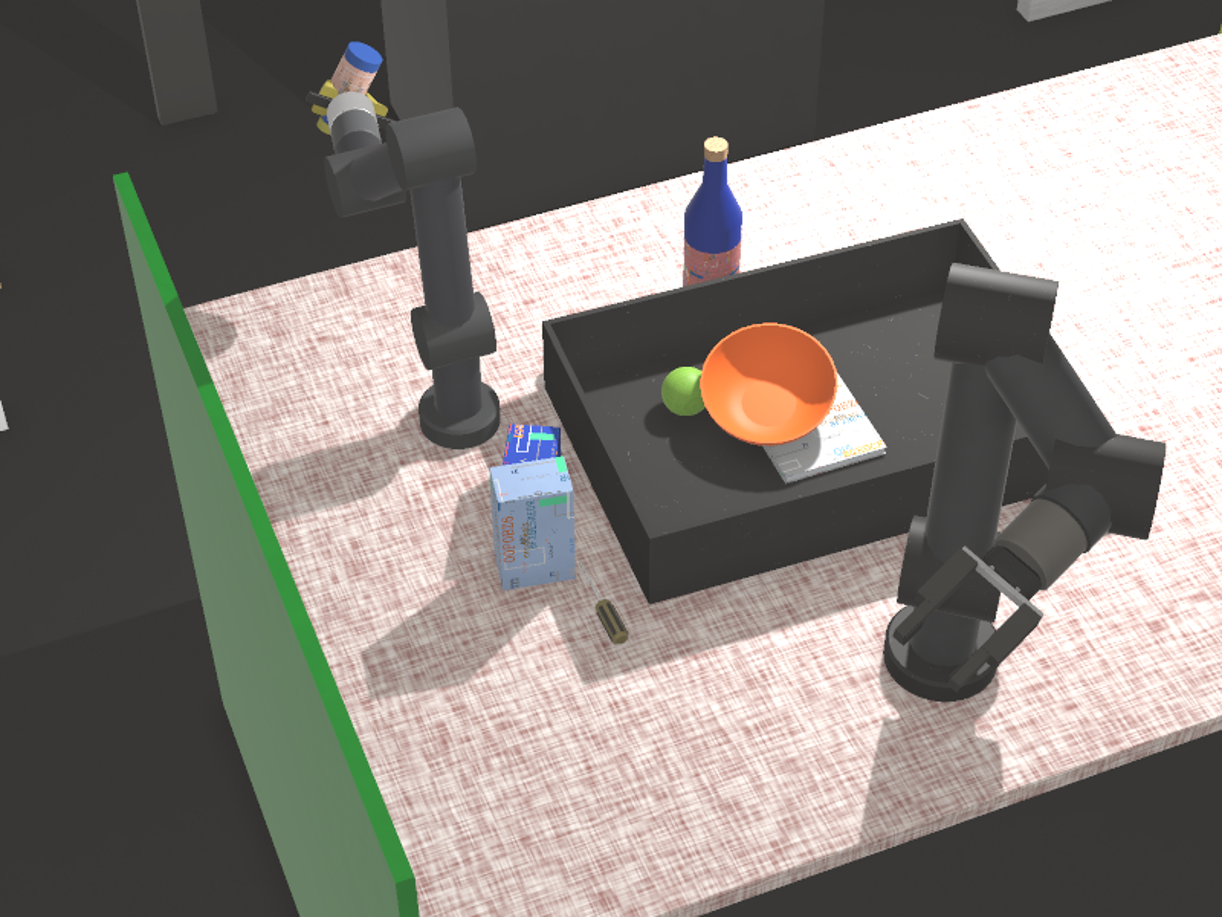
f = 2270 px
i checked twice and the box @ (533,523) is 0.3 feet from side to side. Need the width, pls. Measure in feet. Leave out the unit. 0.3
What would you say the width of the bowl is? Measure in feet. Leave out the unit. 0.5
